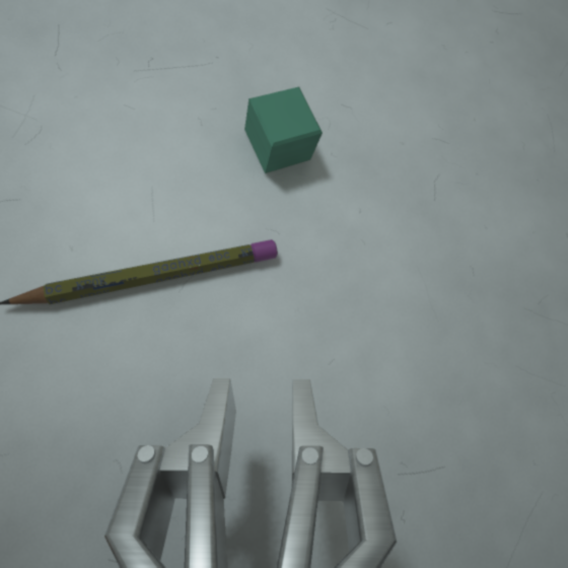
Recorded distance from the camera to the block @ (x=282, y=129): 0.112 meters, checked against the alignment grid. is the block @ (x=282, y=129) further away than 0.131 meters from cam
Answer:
No.
